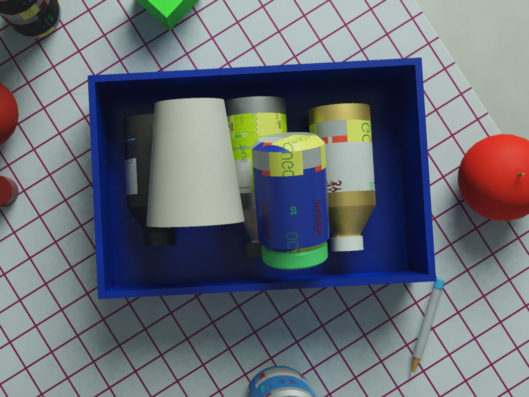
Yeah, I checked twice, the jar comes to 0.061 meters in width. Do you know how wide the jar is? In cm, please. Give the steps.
Real span = 6.1 cm (as stated)
Answer: 6.1 cm
